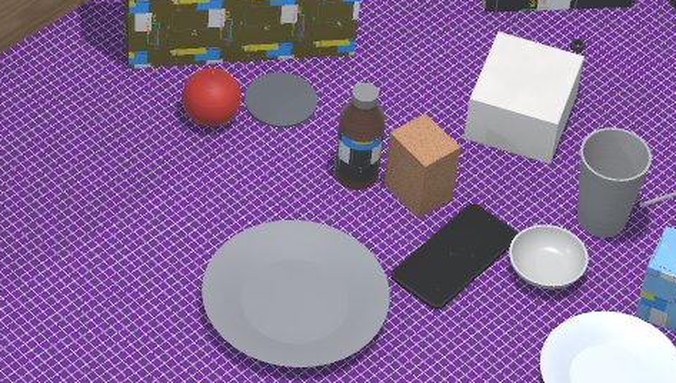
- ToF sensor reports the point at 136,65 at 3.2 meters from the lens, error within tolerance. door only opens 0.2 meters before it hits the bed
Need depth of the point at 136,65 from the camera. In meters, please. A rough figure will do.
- 3.2 meters.
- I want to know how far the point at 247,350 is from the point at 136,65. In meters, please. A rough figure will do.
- 0.5 meters.
